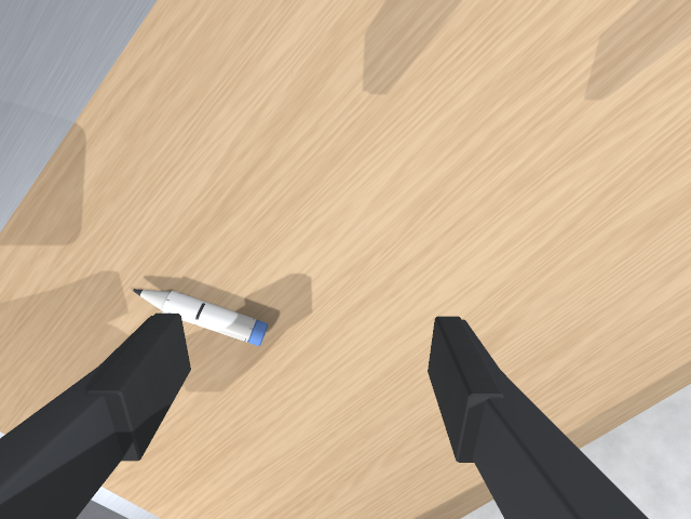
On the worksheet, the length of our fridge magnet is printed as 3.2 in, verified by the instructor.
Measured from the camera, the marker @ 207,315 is 8.9 in away.
